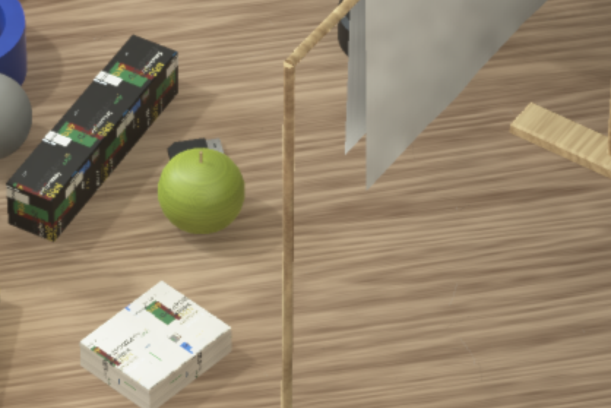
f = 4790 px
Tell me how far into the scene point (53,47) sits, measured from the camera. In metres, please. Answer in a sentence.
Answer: Point (53,47) sits about 3.69 m away.
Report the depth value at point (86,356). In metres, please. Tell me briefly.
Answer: About 3.43 m from the camera.
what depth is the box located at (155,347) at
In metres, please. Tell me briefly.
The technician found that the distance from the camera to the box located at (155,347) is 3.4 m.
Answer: 3.4 m.
